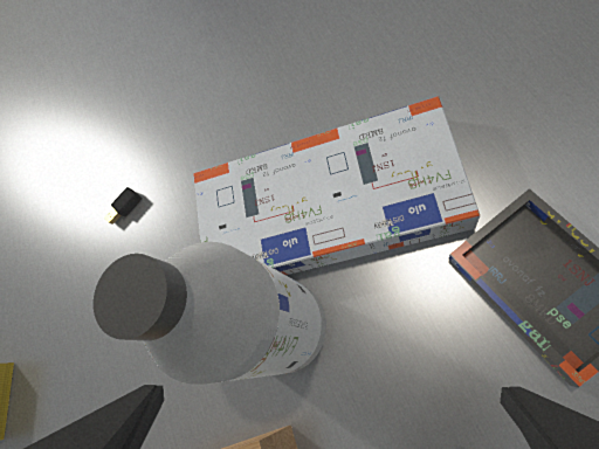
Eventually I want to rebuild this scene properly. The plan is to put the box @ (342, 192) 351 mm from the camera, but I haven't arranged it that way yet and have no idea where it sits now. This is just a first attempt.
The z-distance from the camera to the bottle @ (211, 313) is 165 mm.
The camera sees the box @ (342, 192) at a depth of 283 mm.
